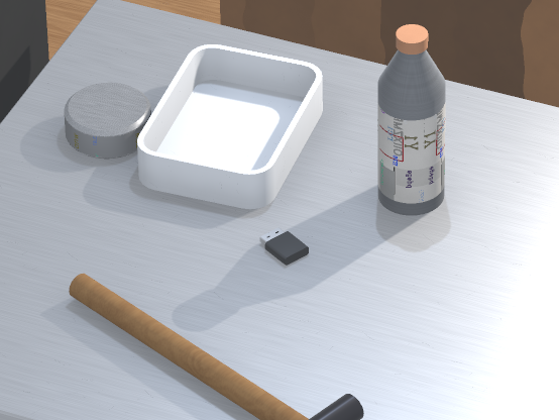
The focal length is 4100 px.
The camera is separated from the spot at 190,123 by 402 centimeters.
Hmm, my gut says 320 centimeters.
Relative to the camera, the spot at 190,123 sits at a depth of 402 centimeters.
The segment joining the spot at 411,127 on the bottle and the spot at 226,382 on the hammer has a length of 33 centimeters.
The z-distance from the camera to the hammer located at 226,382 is 369 centimeters.
